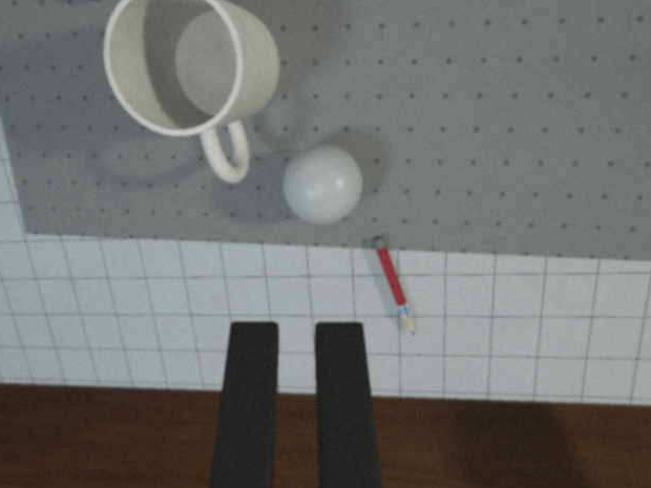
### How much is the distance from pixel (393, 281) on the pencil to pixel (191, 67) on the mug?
The distance is about 8.5 inches.

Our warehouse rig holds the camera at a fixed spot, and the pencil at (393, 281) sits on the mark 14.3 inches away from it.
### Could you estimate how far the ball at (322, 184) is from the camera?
11.7 inches.

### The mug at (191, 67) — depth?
13.1 inches.

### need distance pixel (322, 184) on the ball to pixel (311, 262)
I get 3.7 inches.

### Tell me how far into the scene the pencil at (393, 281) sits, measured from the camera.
Based on your figure, 14.3 inches.

